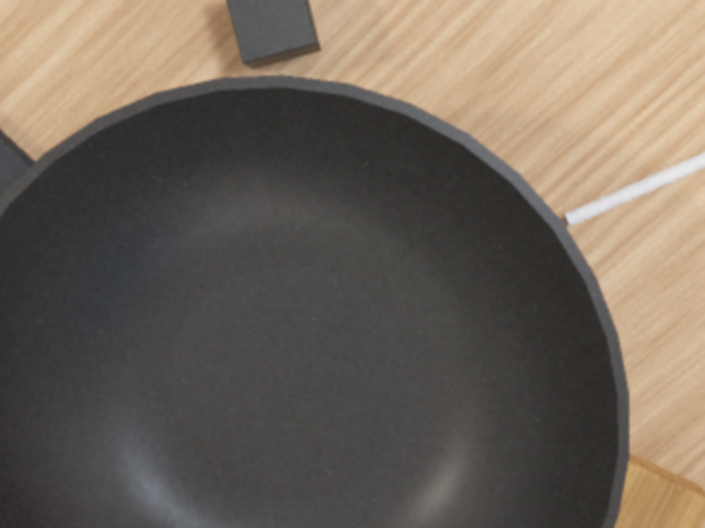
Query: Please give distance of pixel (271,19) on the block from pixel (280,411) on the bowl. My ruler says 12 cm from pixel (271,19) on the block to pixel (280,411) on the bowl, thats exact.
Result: It's 12 cm, as stated.
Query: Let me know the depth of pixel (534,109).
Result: 27.4 cm.
